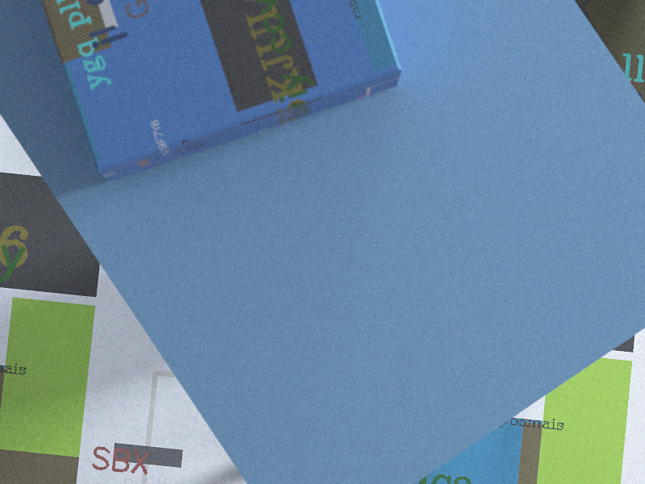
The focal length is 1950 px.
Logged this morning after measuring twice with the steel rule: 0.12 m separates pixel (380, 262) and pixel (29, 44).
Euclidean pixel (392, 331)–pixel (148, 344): 0.604 m
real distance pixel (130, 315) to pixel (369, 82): 0.638 m
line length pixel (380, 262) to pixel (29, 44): 0.12 m
